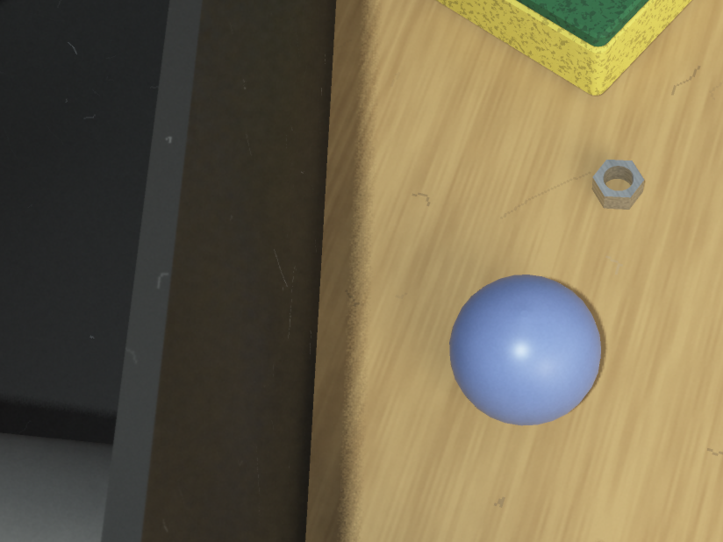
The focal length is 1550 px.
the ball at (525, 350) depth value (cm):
39.1
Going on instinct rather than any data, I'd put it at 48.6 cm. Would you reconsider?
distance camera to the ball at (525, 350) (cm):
39.1
